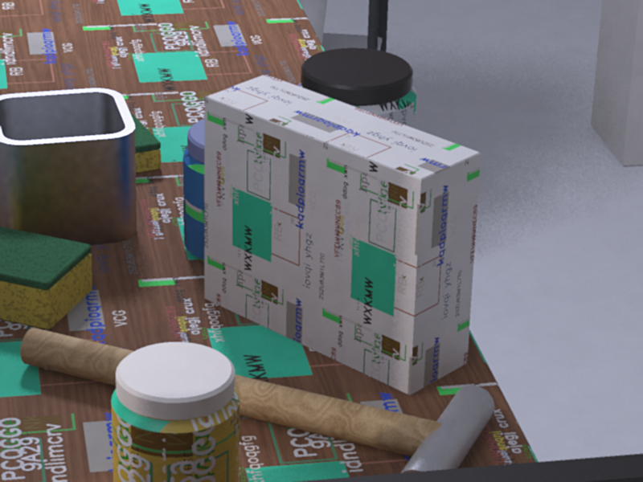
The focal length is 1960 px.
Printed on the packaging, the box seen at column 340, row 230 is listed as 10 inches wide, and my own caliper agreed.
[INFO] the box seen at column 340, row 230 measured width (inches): 10
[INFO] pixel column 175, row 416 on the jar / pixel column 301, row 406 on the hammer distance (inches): 7.9
